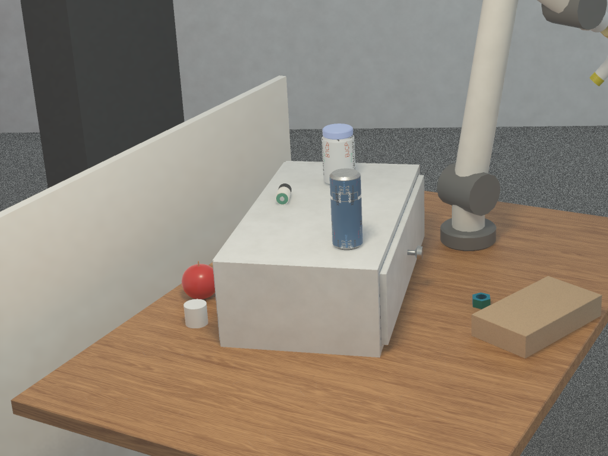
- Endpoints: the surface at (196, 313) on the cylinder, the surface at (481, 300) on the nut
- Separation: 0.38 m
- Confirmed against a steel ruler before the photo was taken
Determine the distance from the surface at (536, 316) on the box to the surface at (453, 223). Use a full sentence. From the surface at (536, 316) on the box to the surface at (453, 223) it is 0.32 m.
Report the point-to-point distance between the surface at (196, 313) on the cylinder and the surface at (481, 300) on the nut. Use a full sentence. A straight line from the surface at (196, 313) on the cylinder to the surface at (481, 300) on the nut would be 0.38 m long.
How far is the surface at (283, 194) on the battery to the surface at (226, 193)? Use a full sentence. The vector from the surface at (283, 194) on the battery to the surface at (226, 193) has a length of 0.33 m.
